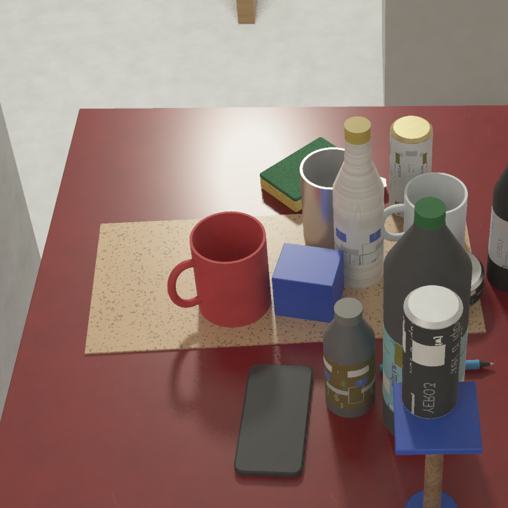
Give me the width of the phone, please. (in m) around 0.07 m
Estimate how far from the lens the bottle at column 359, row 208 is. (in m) around 1.46 m
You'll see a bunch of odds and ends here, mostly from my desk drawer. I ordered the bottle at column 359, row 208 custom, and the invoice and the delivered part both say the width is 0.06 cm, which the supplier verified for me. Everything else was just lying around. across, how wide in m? That 0.06 cm doesn't fit this picture. I'd estimate 0.06 m.
